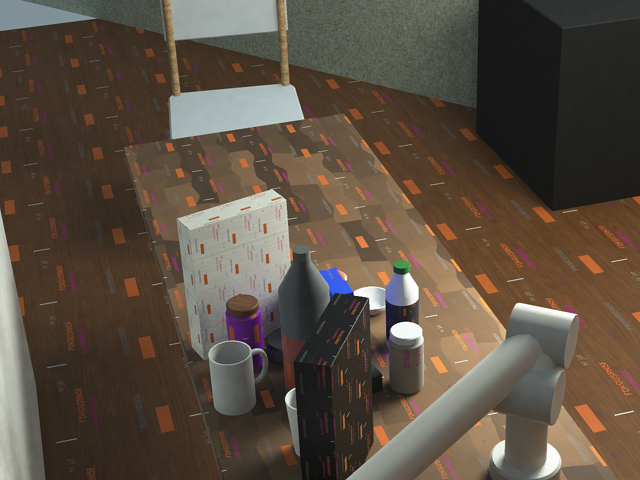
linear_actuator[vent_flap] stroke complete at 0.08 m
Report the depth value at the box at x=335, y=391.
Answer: 1.76 m.
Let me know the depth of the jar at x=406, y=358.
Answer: 2.09 m.
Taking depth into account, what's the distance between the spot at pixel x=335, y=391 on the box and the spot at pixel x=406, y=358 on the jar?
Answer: 0.35 m.
